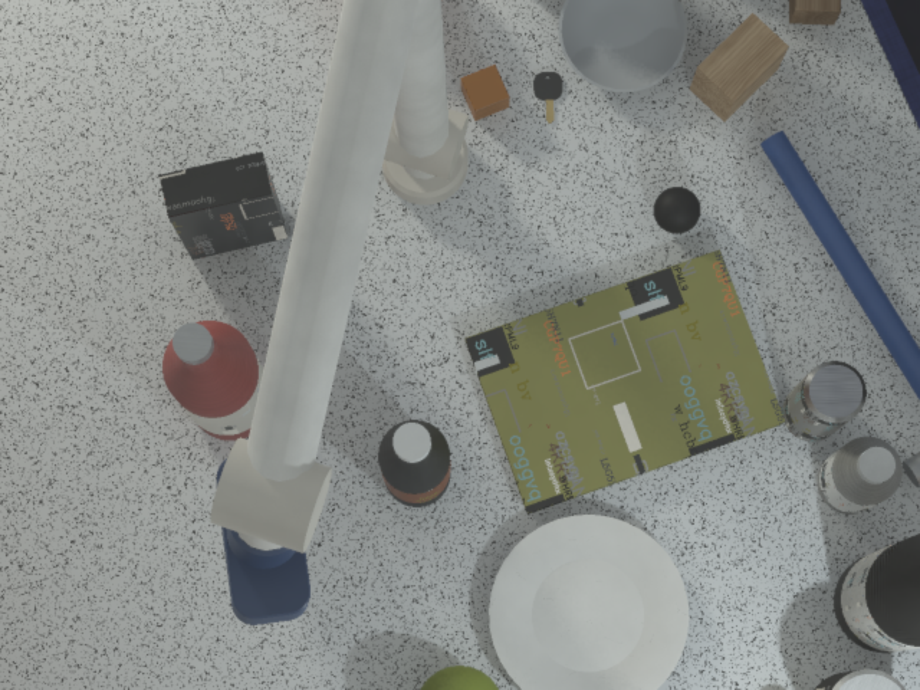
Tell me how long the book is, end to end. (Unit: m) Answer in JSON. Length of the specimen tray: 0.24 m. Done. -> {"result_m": 0.24}
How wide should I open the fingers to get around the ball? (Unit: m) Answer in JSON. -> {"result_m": 0.04}
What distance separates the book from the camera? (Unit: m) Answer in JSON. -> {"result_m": 1.99}
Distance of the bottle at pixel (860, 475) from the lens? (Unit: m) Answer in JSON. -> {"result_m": 1.86}
